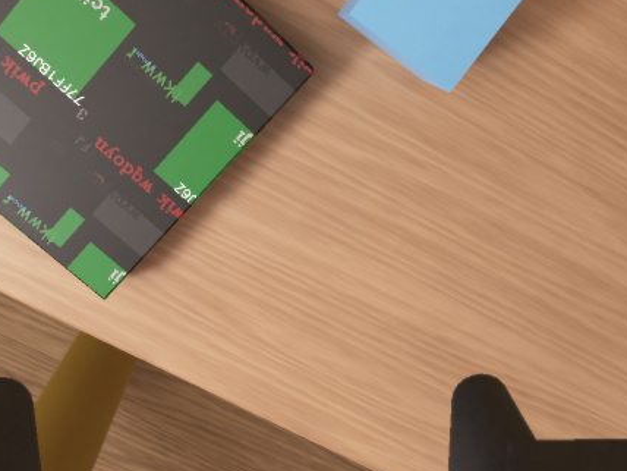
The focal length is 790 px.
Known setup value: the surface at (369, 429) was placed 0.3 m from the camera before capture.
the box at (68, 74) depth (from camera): 0.239 m
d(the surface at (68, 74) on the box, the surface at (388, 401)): 0.163 m
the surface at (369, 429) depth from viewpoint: 0.3 m
